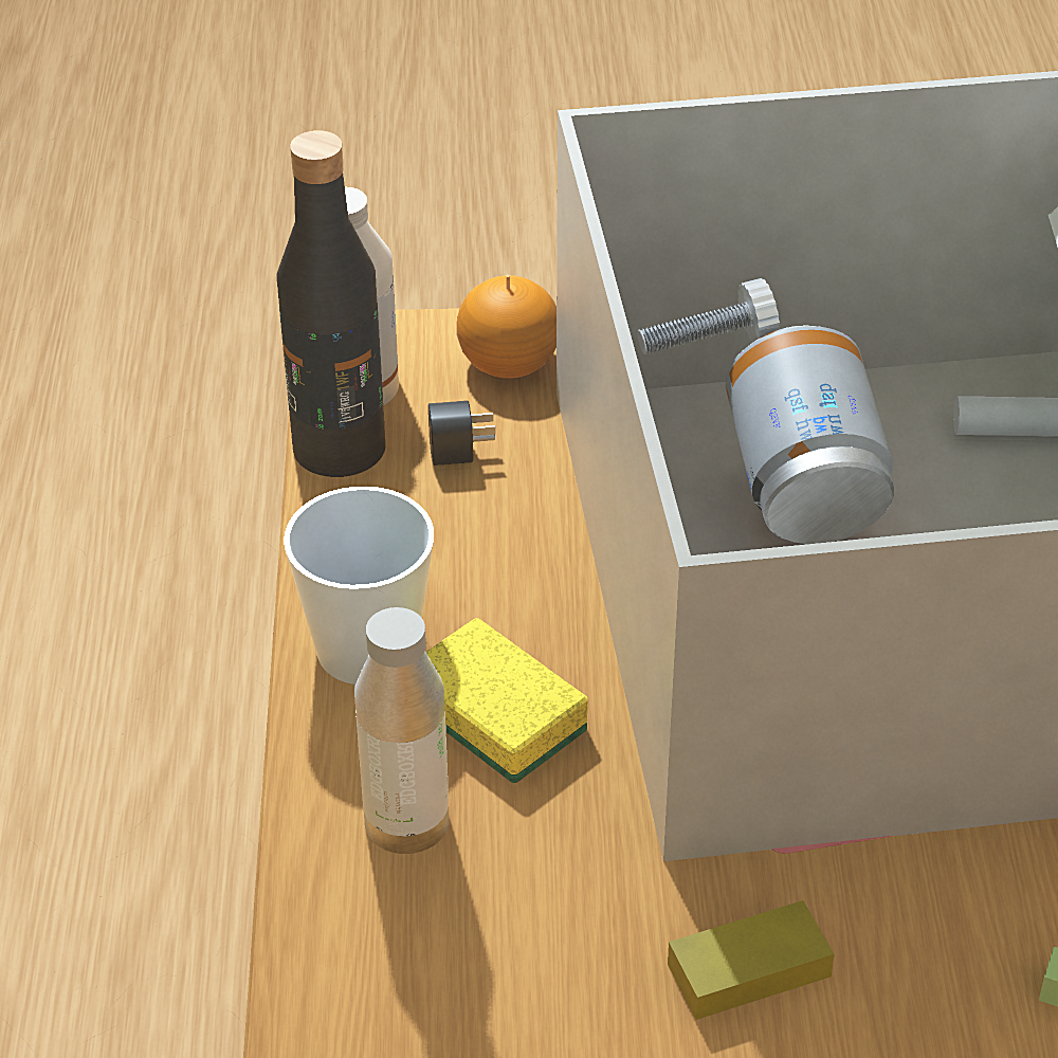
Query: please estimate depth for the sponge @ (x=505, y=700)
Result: 1.33 m
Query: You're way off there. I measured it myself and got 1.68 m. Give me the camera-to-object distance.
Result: 1.68 m
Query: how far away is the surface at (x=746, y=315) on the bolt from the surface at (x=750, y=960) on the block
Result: 0.52 m
